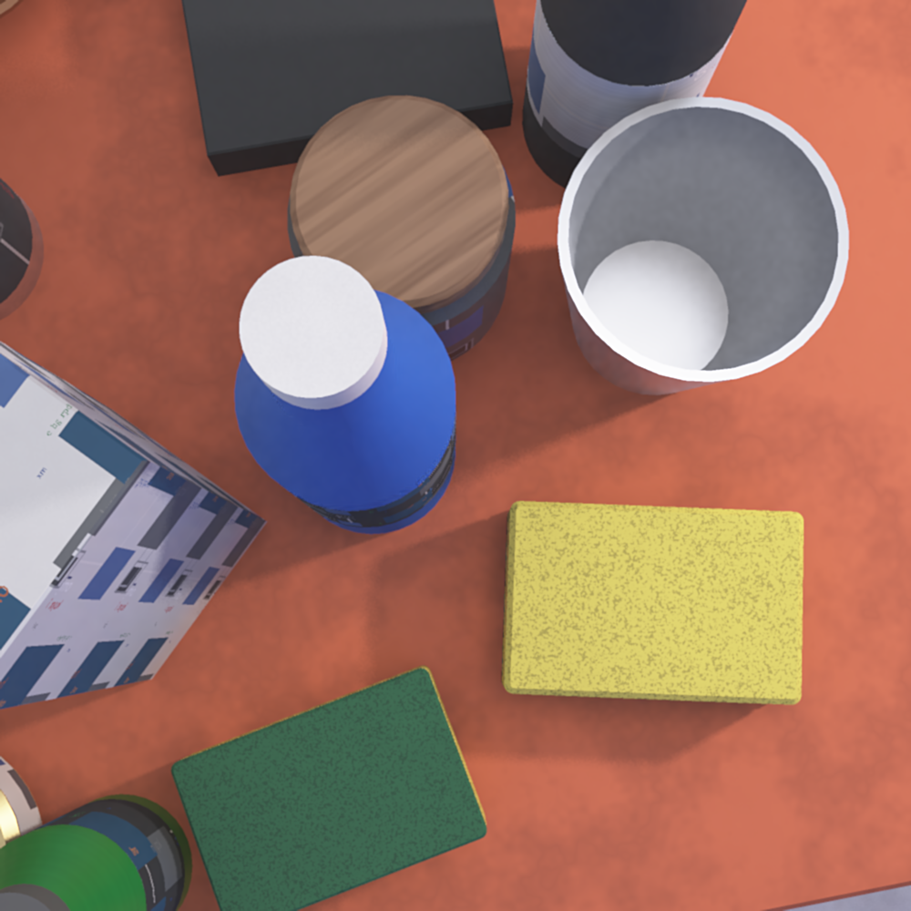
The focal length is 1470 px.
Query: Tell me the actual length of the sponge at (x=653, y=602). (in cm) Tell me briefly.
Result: 10cm, roughly.
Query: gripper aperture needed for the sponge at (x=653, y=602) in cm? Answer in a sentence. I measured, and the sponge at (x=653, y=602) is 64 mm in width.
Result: The stated value is 6.4cm.
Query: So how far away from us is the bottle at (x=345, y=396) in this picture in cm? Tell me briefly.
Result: 31.1cm.
